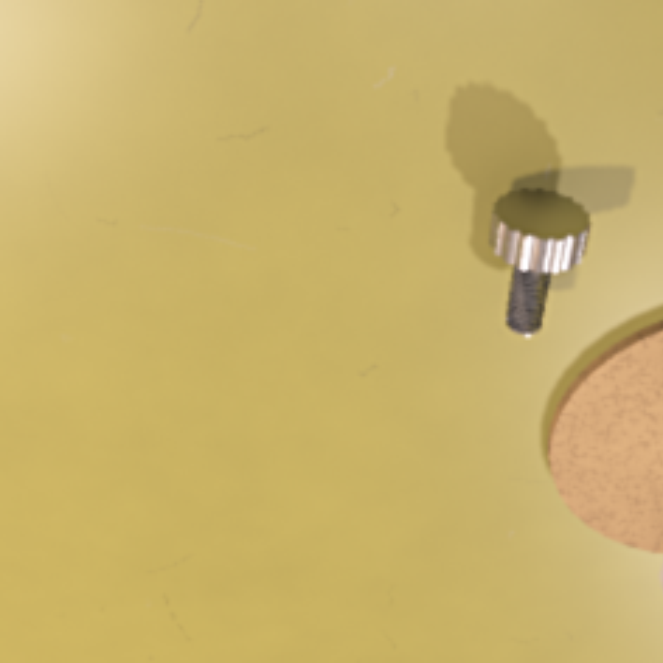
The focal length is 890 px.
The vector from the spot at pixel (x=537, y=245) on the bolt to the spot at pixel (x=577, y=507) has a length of 12 cm.
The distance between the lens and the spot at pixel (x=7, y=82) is 21 cm.
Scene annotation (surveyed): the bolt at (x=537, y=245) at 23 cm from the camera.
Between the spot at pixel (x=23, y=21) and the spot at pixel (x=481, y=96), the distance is 12 cm.
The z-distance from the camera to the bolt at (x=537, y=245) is 23 cm.
